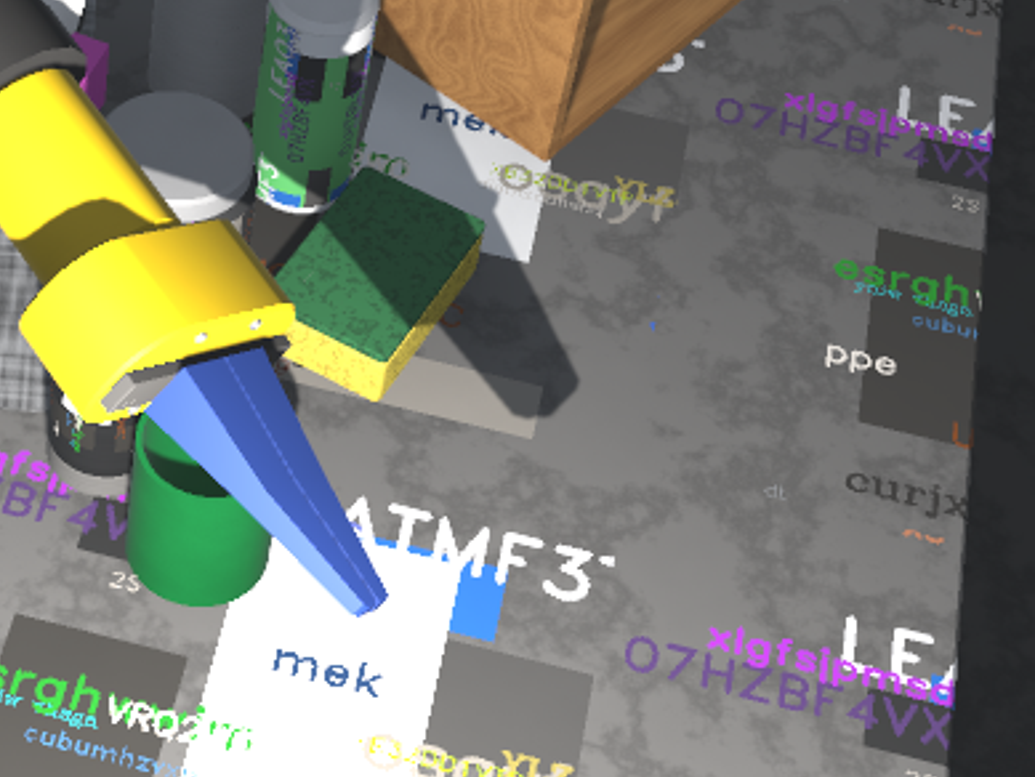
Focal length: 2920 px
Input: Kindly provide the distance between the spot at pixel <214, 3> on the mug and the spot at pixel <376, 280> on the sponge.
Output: around 17 centimetres
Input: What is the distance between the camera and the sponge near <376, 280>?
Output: around 141 centimetres
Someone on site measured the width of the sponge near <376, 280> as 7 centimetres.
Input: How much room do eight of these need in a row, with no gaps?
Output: 56 centimetres
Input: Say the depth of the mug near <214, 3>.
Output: around 137 centimetres
